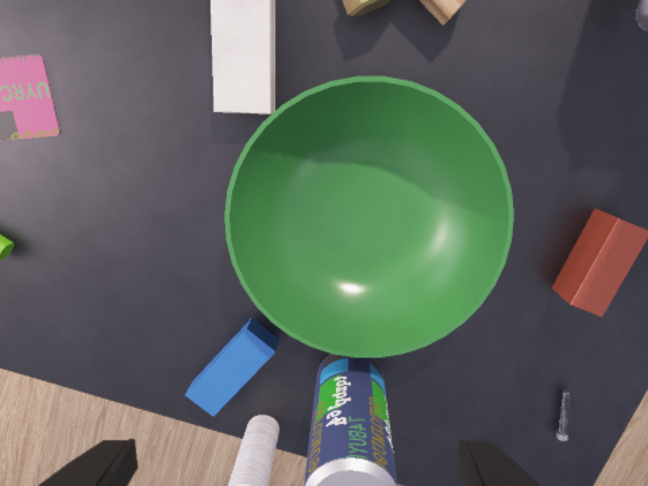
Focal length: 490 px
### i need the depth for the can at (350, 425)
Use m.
Depth: 0.292 meters.

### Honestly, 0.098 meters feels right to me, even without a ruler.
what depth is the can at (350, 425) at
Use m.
Roughly 0.292 meters.

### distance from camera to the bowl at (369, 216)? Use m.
Somewhere near 0.358 meters.

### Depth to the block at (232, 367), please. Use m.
0.377 meters.

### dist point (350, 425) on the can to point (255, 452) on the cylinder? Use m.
~0.108 meters

